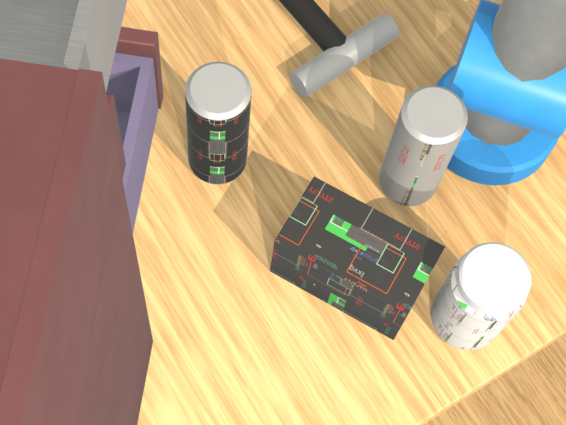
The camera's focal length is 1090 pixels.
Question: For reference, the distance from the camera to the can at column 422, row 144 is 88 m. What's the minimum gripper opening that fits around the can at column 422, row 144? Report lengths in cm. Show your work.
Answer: 88 m can't be right, so I'll go by the picture.
Depth ≈ 88.3 cm
Edge pixels: (392, 134), (451, 157)
Size in pixels = √((451 - 392)² + (157 - 134)²) = 63 px
Physical size = depth · size in pixels / focal length = 88.3 · 63 / 1090 = 5.1 cm
